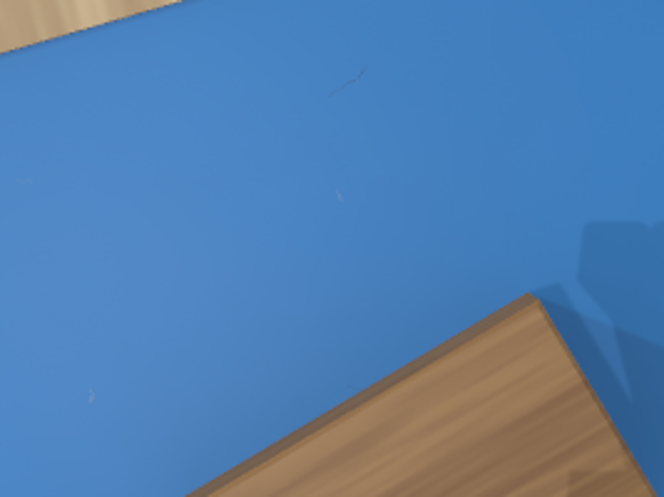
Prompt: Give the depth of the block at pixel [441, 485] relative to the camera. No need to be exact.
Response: Approx. 14in

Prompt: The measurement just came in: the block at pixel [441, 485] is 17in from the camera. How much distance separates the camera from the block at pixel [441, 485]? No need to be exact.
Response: 17in

